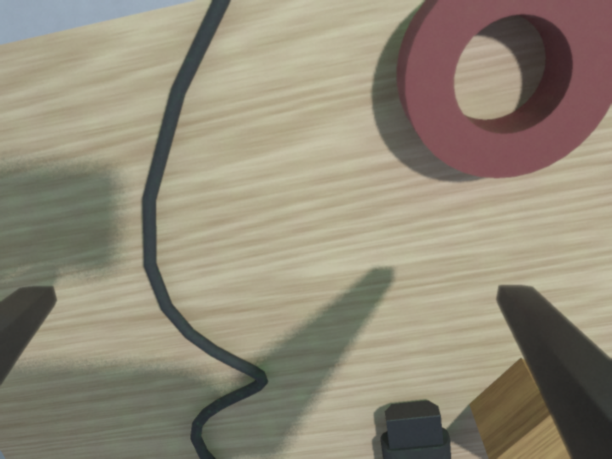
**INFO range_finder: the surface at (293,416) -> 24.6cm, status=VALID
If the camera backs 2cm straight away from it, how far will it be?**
That would be 26.6cm.

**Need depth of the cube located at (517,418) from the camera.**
It's 21cm away.

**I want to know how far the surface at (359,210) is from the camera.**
20cm.

